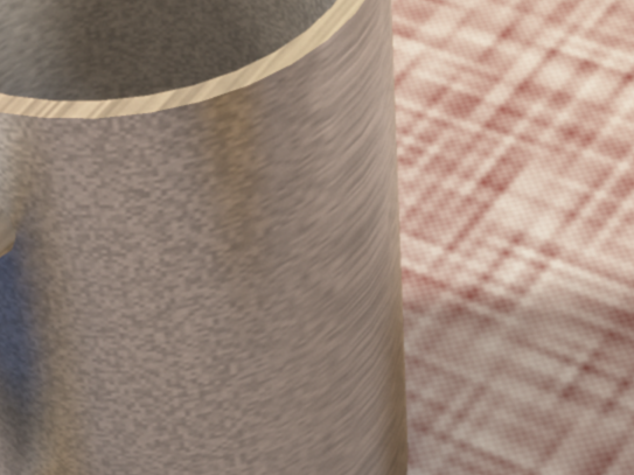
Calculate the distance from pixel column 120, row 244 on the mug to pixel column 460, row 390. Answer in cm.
9.6 centimeters
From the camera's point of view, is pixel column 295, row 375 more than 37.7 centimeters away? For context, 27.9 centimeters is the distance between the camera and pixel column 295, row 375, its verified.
no
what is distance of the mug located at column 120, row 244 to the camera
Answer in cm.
25.6 centimeters
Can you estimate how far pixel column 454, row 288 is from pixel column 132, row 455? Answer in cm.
8.6 centimeters
